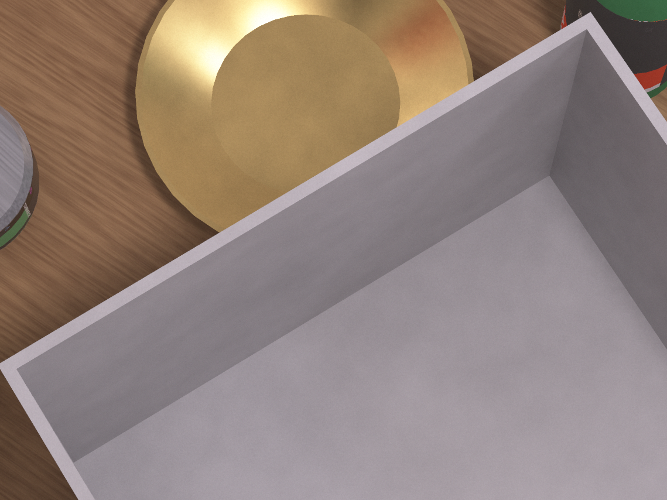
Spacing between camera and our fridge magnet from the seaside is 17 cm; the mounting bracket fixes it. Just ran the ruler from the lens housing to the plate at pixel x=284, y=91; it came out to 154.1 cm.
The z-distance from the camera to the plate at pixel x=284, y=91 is 154.1 cm.
